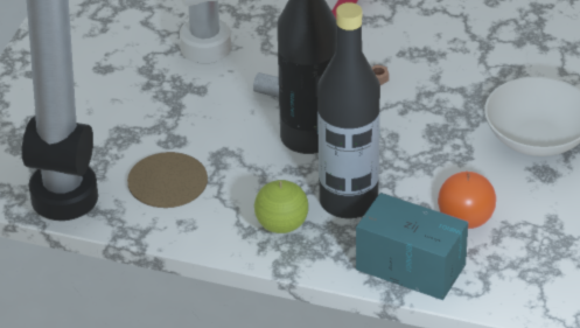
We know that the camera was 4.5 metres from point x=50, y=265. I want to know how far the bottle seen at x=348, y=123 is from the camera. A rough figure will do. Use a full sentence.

Relative to the camera, the bottle seen at x=348, y=123 sits at a depth of 2.8 metres.

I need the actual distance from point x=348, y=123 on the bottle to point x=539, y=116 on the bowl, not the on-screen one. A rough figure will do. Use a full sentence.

The vector from point x=348, y=123 on the bottle to point x=539, y=116 on the bowl has a length of 0.4 metres.

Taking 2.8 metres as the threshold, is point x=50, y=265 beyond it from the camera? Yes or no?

Yes

